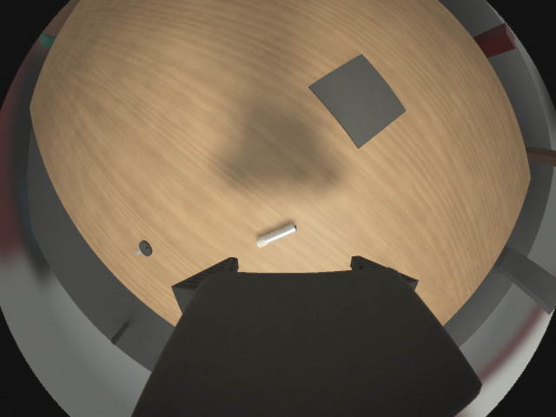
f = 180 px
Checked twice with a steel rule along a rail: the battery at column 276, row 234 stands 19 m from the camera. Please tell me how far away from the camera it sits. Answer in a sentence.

That 19 m doesn't fit this picture. I'd estimate 18.6cm.

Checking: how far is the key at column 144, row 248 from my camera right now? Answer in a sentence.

That's 21.2cm.

